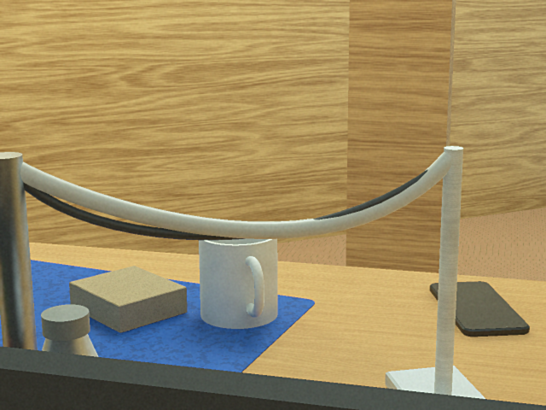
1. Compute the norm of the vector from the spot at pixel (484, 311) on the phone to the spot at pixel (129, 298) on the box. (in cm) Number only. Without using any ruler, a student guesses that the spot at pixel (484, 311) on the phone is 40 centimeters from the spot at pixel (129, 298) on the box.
37
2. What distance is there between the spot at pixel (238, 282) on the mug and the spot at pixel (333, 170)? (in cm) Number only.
296
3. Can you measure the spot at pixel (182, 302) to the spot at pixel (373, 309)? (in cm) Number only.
21
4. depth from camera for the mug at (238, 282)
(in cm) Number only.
91
